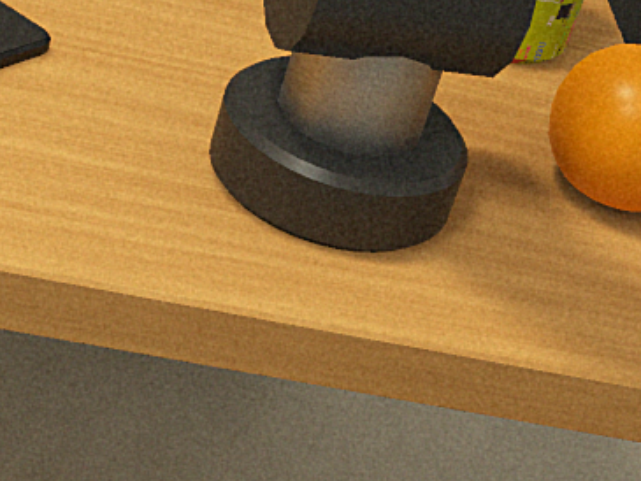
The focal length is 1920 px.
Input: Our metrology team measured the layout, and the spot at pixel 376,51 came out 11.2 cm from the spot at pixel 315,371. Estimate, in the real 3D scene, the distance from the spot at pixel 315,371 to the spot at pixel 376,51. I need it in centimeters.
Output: 11.2
